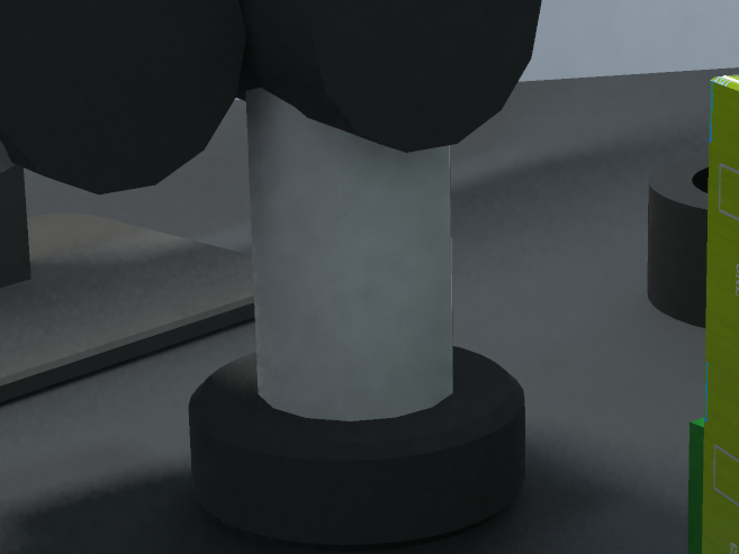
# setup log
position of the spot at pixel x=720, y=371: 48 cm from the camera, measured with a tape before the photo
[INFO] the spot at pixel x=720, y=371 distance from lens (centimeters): 48
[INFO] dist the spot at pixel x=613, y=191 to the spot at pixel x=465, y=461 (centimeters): 41
